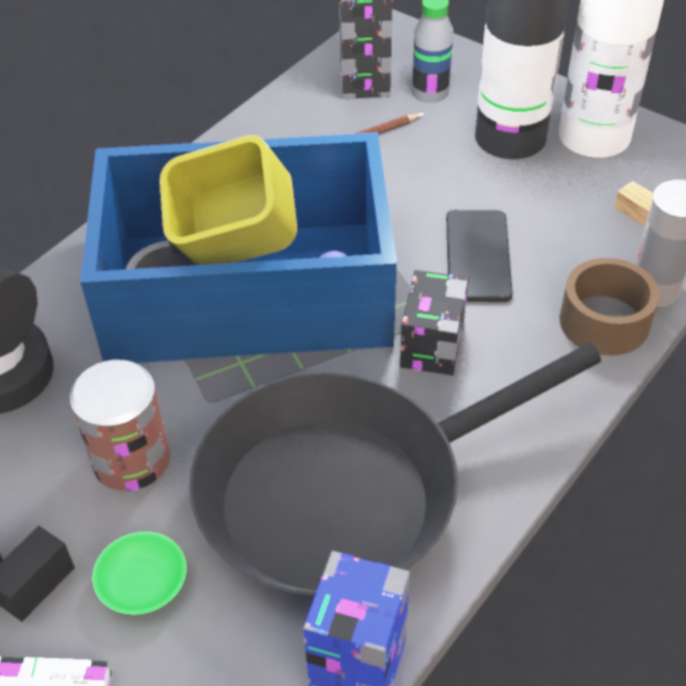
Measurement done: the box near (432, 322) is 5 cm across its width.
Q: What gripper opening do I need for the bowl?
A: 7 cm
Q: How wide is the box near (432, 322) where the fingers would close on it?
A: 5 cm
